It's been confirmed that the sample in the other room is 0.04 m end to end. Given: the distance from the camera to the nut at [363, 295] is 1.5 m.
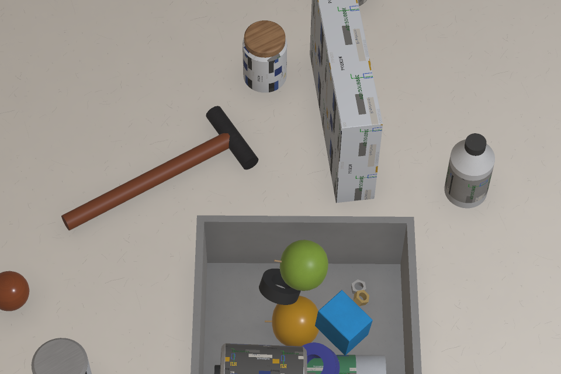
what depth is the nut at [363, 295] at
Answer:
1.5 m
